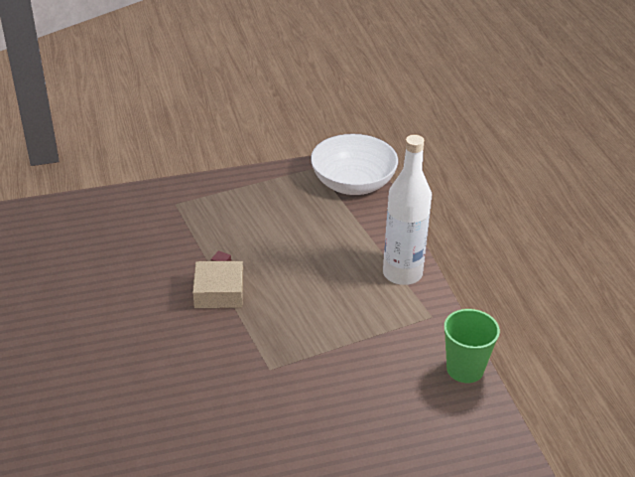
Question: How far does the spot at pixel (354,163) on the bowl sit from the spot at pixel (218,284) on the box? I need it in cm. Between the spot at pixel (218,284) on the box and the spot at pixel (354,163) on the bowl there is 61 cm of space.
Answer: 61 cm

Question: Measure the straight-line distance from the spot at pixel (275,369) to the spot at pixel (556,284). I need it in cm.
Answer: about 191 cm

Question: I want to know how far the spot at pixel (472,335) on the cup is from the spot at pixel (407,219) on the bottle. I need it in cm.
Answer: about 29 cm

